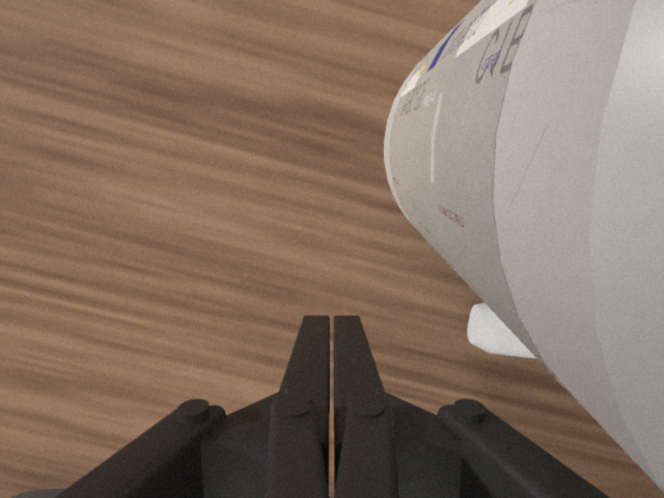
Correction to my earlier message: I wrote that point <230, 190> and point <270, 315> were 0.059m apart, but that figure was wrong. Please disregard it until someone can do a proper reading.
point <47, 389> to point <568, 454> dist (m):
0.187
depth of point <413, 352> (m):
0.148
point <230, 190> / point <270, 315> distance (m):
0.043
